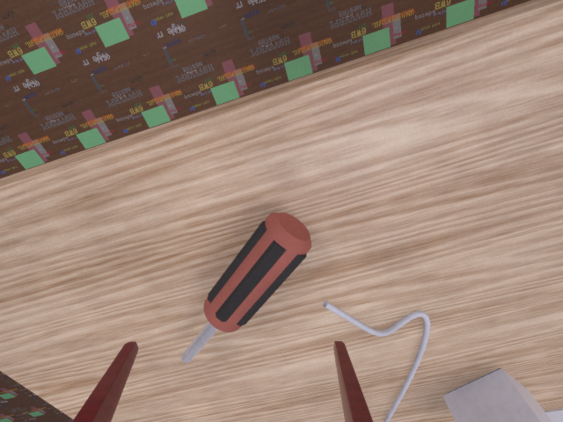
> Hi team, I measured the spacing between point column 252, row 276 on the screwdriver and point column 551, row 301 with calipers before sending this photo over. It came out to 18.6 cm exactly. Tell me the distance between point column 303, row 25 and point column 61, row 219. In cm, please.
72 cm
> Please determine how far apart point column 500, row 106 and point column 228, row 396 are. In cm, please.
24.2 cm
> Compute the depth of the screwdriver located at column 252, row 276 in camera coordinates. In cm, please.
11.7 cm
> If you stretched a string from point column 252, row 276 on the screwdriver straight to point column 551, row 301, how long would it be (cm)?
18.6 cm
